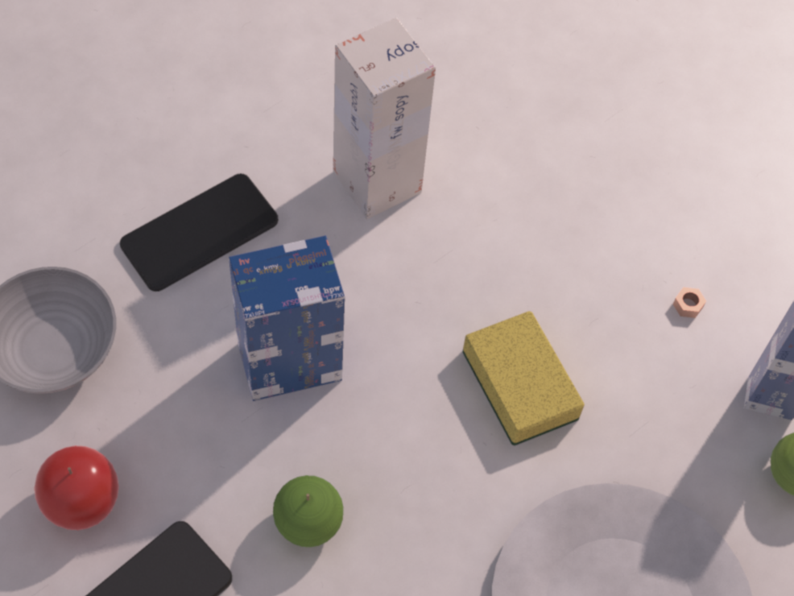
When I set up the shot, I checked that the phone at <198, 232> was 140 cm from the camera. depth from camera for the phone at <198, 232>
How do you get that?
Depth = 140.0 cm (from the question)
No estimate is needed, so the answer is 140.0 cm.
